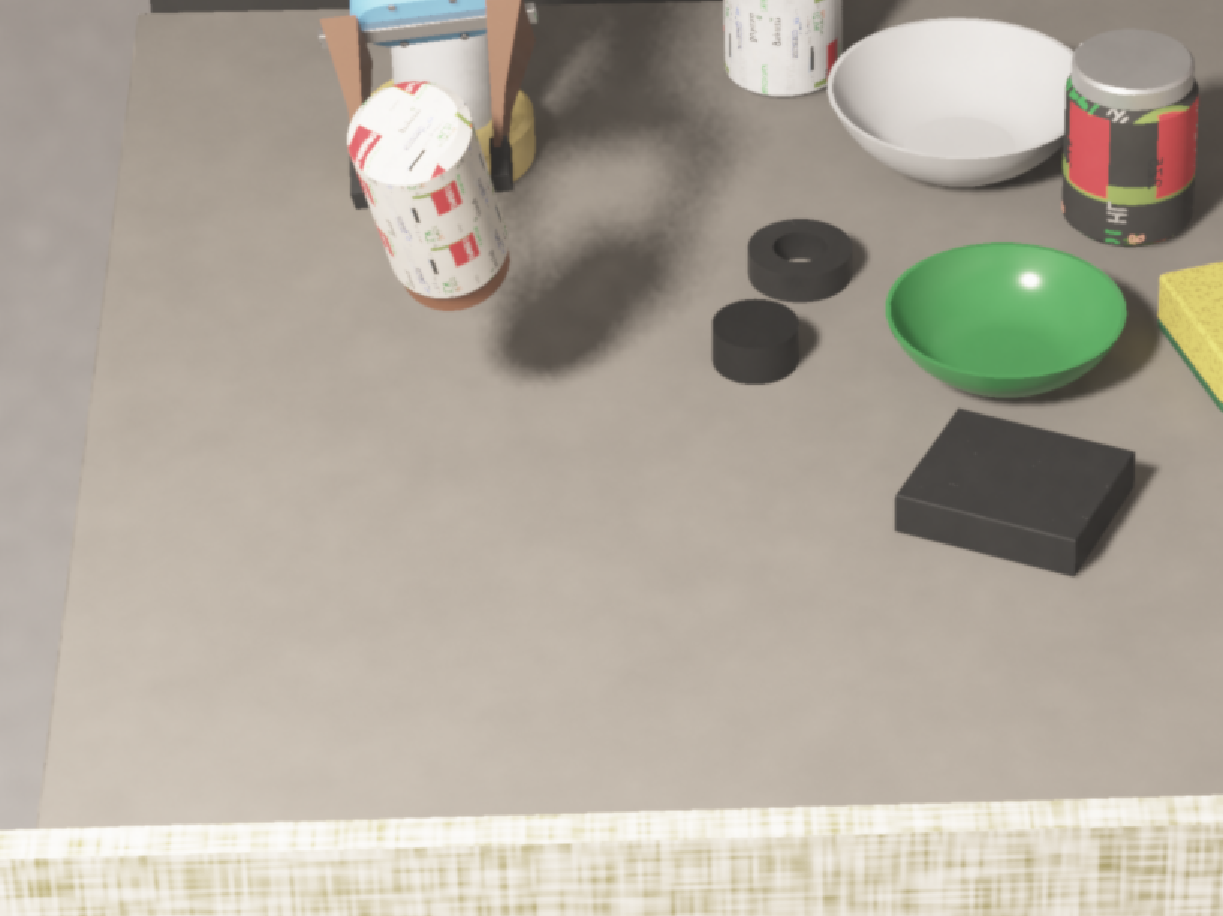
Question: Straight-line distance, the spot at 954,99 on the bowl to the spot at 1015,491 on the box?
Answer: 0.44 m

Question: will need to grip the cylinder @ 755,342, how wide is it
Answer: 0.05 m

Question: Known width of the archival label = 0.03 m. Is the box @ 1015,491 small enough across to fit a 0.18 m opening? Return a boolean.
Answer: True

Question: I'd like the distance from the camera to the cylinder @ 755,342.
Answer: 3.04 m

